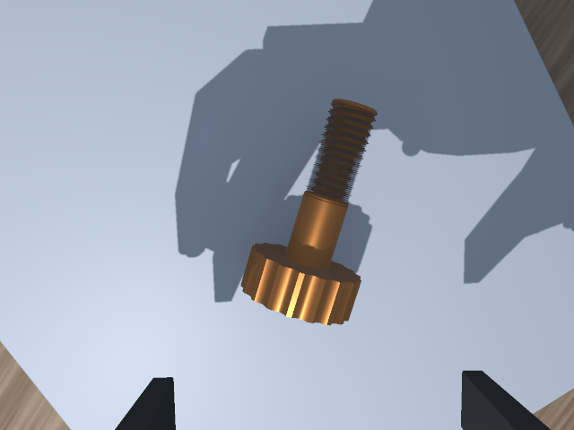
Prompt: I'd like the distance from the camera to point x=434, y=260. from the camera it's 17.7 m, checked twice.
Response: I think there's been a mix-up: it looks like 17.7 cm, not 17.7 m.

